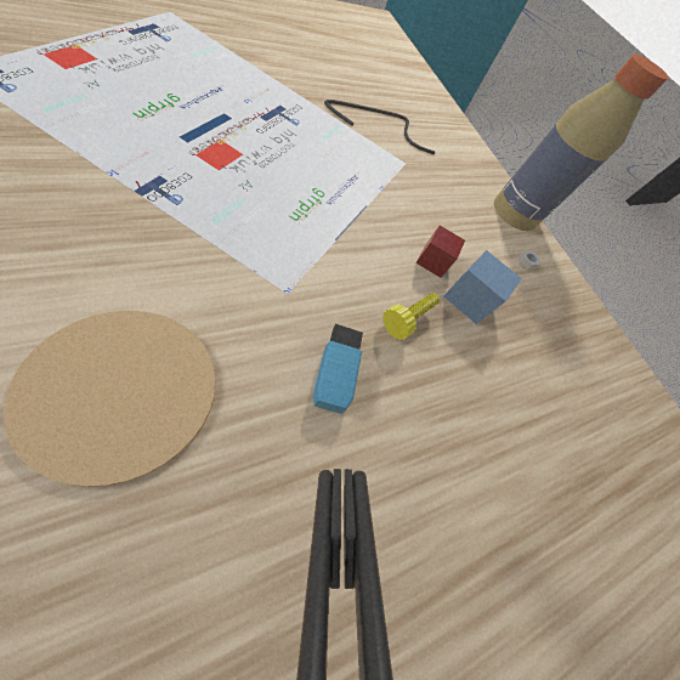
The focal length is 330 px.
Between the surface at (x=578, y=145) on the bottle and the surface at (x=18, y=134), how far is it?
418mm
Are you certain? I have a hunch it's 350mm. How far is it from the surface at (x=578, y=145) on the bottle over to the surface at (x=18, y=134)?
418mm
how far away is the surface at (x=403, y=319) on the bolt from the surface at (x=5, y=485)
218mm
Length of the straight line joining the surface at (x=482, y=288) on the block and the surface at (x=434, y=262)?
47mm
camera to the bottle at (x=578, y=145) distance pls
265mm
